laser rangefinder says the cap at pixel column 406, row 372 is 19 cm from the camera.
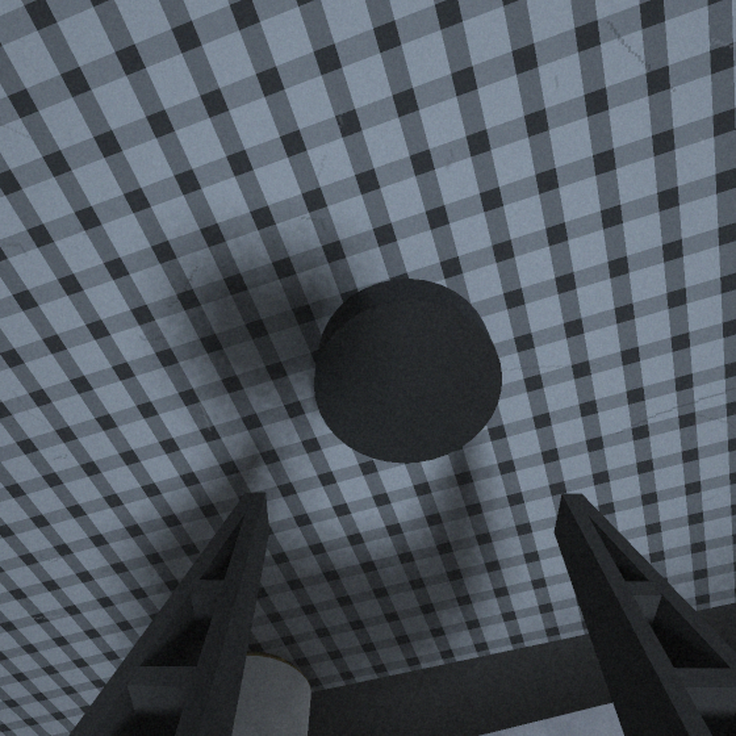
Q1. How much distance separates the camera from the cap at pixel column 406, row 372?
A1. The depth is 19 cm.

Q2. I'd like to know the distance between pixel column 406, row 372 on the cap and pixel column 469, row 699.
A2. Straight line: 21.6 cm.

